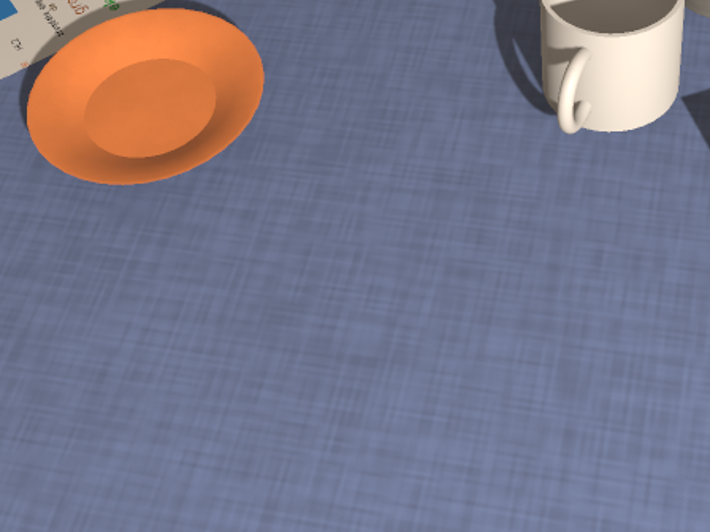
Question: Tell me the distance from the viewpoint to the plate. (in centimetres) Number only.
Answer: 100.7

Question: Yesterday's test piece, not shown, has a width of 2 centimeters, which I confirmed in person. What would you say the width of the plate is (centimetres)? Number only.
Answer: 16.2

